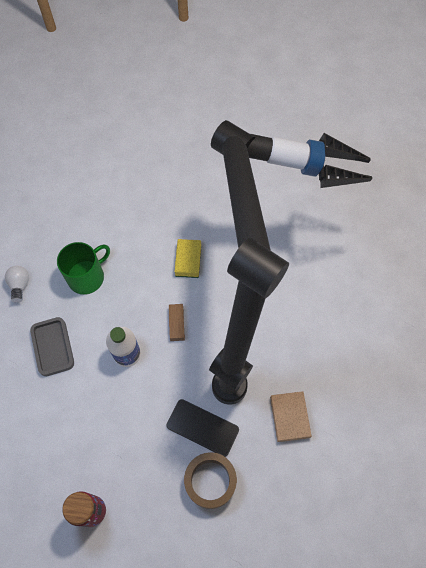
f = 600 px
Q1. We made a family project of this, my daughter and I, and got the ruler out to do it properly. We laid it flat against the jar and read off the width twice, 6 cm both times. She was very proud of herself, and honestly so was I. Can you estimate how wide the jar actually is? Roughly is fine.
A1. 6 cm.

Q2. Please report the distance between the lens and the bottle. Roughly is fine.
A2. 117 cm.

